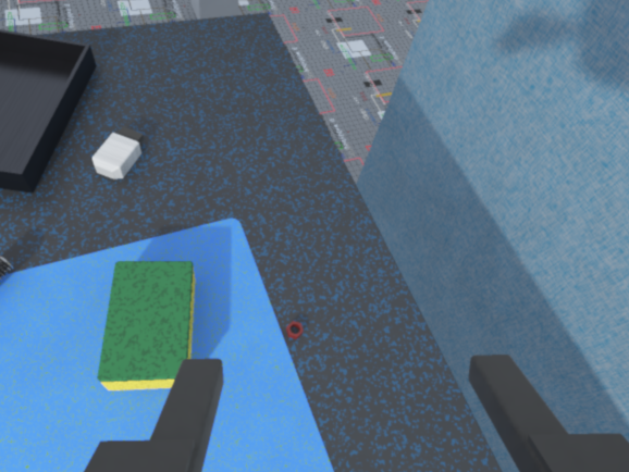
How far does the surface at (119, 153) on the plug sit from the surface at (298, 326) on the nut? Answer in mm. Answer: 245 mm
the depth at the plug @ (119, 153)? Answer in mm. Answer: 445 mm
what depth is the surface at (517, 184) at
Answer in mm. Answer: 655 mm
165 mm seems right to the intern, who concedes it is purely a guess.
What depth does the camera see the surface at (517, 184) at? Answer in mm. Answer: 655 mm
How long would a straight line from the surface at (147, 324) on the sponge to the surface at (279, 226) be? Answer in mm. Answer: 160 mm
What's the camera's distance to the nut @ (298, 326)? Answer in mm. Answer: 401 mm
